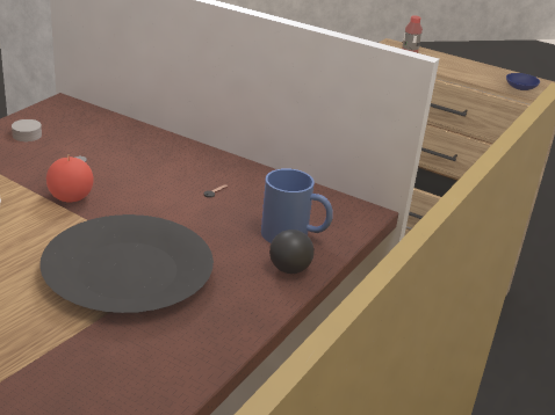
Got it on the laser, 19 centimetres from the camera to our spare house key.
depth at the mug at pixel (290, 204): 125.6 centimetres
